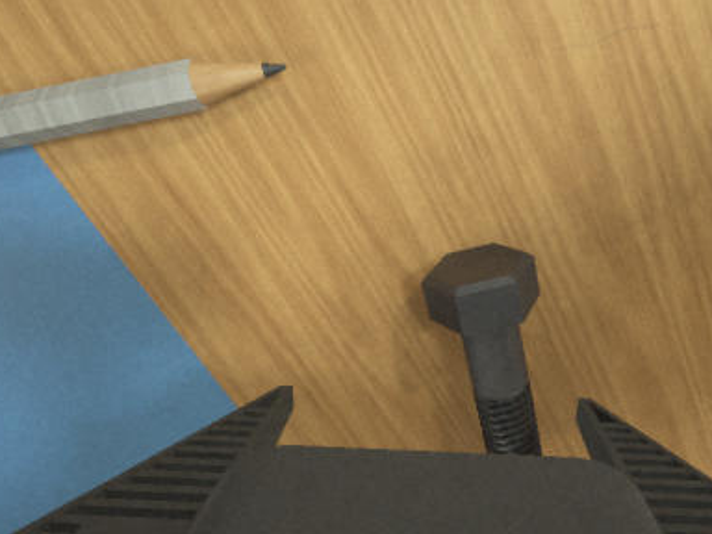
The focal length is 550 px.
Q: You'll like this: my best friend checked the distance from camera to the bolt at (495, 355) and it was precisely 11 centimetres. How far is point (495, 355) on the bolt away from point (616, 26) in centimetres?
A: 6.9 centimetres
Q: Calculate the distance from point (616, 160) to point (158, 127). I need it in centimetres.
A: 9.3 centimetres
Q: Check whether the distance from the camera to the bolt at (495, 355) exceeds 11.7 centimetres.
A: No
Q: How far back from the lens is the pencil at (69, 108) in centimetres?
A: 10.5 centimetres
